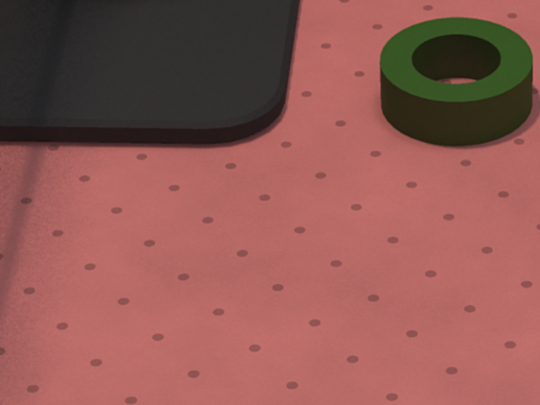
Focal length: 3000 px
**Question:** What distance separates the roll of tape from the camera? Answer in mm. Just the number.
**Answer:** 1045

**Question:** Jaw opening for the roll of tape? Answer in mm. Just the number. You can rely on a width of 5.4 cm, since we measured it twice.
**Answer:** 54

